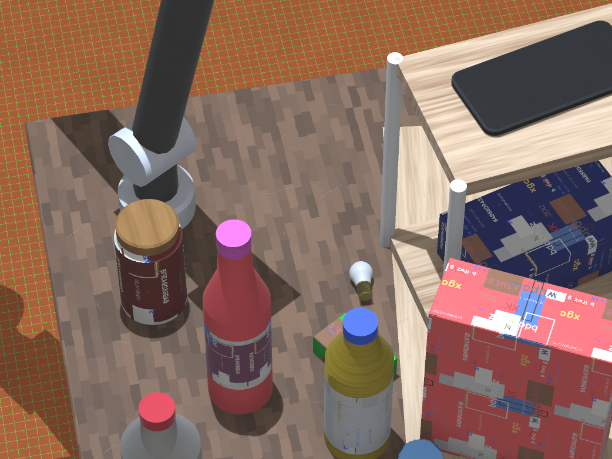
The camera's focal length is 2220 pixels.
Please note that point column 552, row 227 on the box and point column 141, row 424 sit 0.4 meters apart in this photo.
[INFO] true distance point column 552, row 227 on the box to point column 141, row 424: 0.4 meters
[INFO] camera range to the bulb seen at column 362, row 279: 1.8 meters
